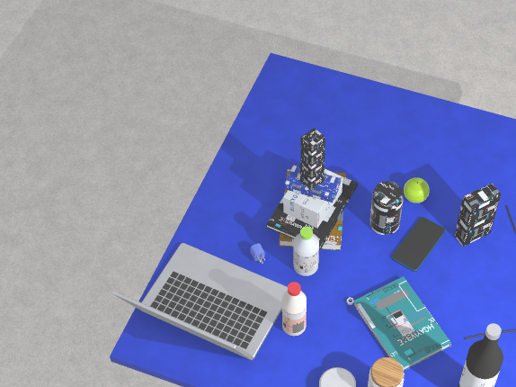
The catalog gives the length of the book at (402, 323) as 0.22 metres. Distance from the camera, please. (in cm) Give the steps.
Actual size = 22.0 cm, as given
Edges: (378, 288), (426, 358)
Apparent size = √((426 − 378)² + (358 − 288)²) = 85 px
Focal length ≈ 1030 px
Depth = focal length × actual size / apparent size = 1030 × 22.0 / 85 = 266.6 cm
